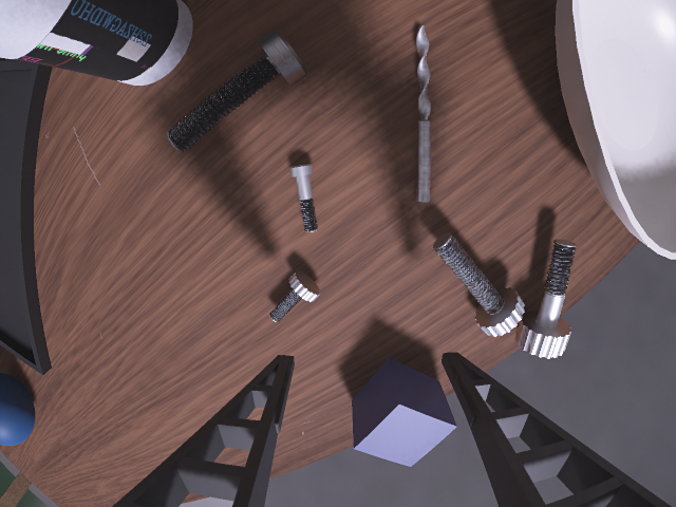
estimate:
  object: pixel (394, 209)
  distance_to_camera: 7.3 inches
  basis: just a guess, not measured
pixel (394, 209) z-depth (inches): 5.4
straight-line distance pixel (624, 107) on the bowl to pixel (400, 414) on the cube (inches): 7.6
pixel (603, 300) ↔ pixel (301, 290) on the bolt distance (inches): 23.5
